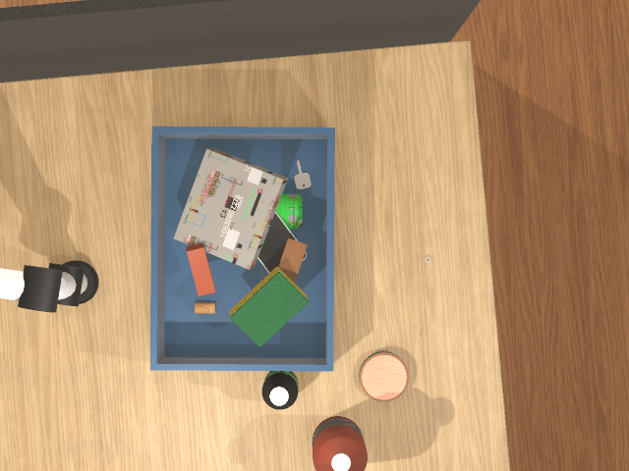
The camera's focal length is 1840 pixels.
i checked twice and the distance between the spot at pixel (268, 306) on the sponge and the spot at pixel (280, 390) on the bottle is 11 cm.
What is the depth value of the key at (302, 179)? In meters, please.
2.32
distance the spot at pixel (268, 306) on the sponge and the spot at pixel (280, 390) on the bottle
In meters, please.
0.11
